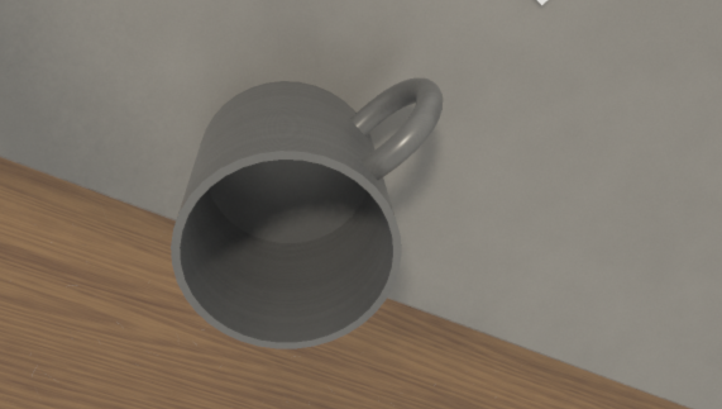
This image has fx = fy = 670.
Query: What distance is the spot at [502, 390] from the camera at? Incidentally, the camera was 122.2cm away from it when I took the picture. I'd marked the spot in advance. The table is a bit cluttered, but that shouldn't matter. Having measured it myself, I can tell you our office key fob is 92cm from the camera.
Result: 122.2cm from the camera.
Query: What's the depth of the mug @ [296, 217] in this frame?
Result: That's 32.2cm.
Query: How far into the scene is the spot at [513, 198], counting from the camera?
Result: Depth: 33.3cm.
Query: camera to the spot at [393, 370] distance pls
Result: The camera is 117.6cm from the spot at [393, 370].
